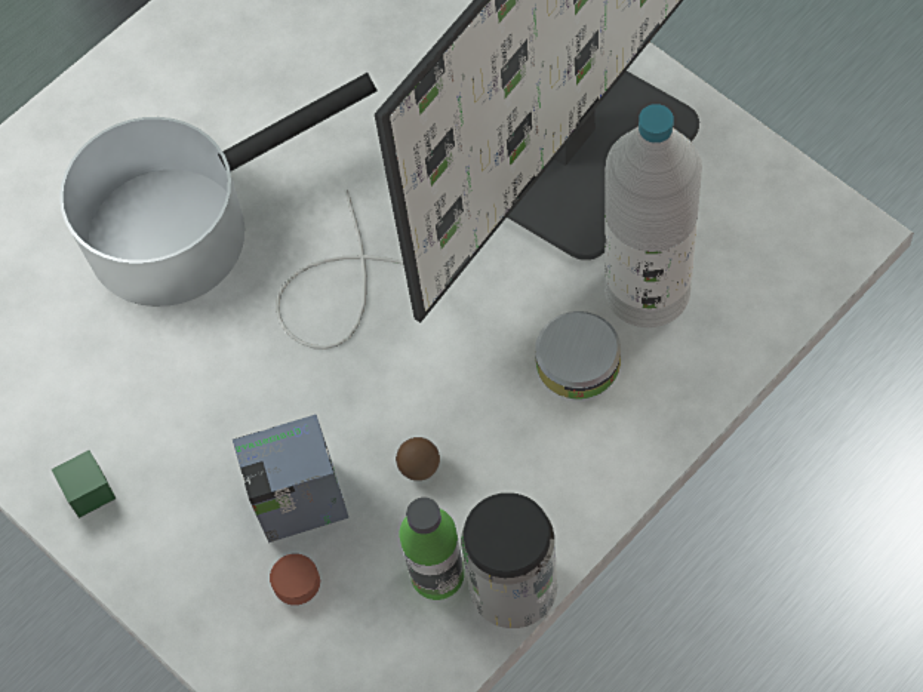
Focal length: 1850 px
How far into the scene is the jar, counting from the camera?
1.62 metres

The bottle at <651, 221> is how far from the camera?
1.69 metres

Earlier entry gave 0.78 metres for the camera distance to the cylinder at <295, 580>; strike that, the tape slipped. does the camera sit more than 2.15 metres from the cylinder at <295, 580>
No

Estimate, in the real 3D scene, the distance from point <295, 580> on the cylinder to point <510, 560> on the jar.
0.25 metres

